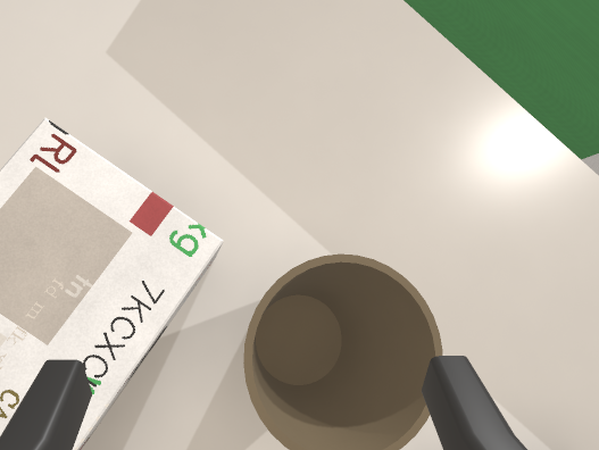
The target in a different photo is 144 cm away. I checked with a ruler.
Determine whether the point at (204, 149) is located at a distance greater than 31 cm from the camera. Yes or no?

no

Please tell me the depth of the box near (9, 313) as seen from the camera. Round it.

Approximately 14 cm.

